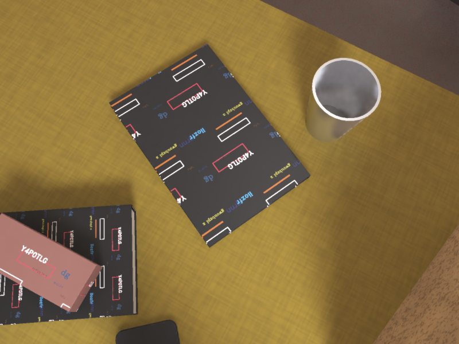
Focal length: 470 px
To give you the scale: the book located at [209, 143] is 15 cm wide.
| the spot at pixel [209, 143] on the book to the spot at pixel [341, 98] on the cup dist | 17 cm |
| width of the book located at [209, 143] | 15 cm |
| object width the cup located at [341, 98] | 10 cm |
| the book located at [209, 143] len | 22 cm |
